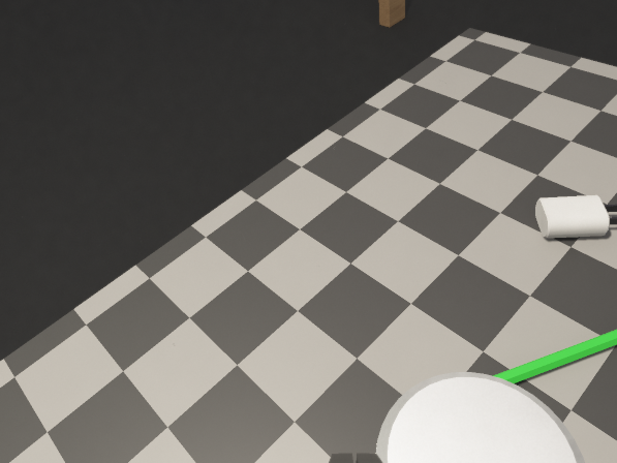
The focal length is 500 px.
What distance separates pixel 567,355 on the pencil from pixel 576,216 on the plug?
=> Somewhere around 4.2 inches.
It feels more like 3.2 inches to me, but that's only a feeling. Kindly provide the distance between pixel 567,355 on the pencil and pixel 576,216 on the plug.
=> Roughly 4.2 inches in a straight line.
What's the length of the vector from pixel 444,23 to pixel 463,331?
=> 74 inches
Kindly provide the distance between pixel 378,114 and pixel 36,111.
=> Somewhere around 70.7 inches.
